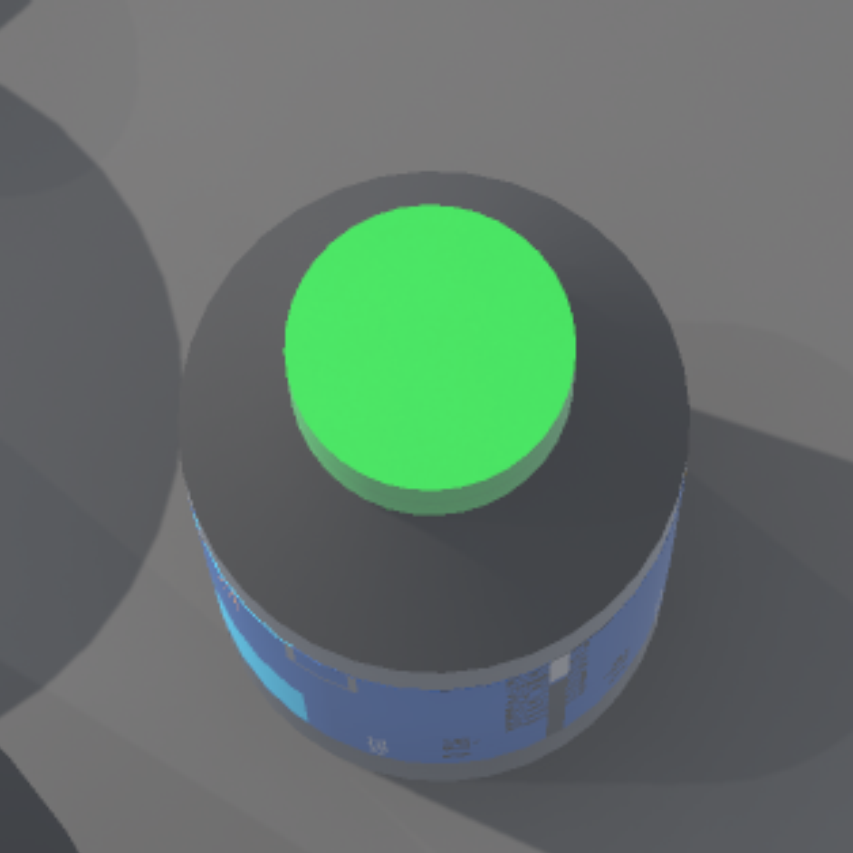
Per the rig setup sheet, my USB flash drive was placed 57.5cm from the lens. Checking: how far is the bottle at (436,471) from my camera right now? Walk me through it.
Real size ≈ 5.4 cm
Edges: (183, 457), (679, 493)
Size in the image = √((679 − 183)² + (493 − 457)²) = 497 px
Focal length ≈ 5360 px
Depth = focal length × real size / size in the image = 5360 × 5.4 / 497 = 58.2 cm
